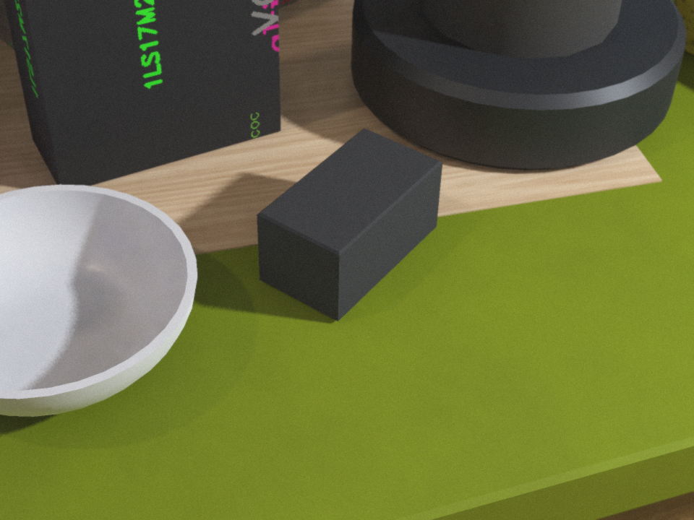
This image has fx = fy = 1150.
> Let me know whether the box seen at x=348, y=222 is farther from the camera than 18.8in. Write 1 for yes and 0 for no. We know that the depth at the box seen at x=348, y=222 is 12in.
0
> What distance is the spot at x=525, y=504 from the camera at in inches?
10.9in.
